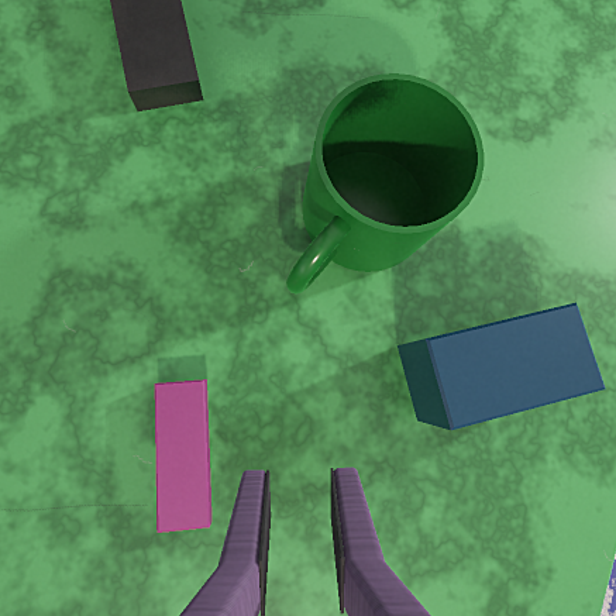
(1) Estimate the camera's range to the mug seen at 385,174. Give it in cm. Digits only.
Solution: 29.4
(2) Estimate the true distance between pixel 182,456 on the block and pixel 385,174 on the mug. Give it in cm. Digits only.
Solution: 19.7
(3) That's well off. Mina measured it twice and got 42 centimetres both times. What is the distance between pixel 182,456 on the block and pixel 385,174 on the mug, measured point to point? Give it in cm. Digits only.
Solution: 42
